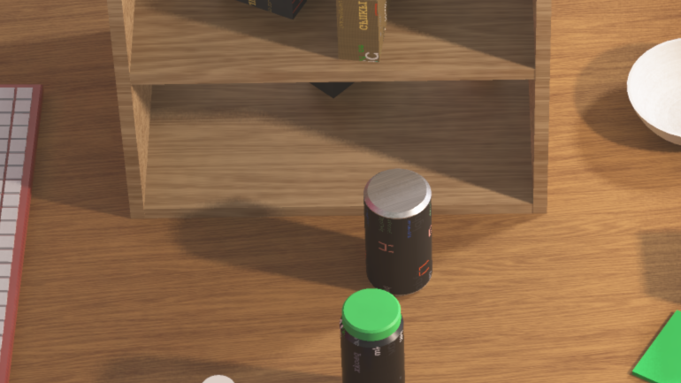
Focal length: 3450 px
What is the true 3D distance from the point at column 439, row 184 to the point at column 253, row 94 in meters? 0.23
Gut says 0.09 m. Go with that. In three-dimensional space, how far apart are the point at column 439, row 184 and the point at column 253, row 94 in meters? 0.23
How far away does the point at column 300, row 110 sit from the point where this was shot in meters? 3.58
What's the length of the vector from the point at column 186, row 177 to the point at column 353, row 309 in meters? 0.36
